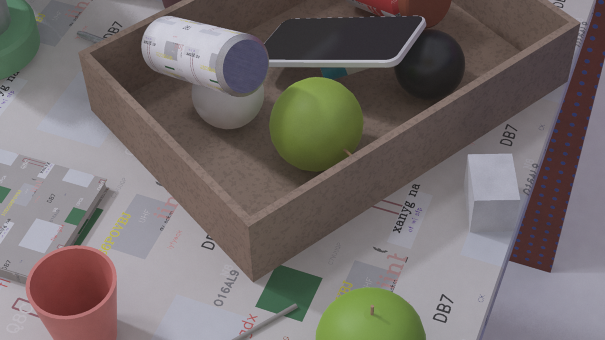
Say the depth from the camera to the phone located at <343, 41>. Approx. 104.1 cm.
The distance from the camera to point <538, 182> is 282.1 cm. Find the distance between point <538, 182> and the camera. 282.1 cm.
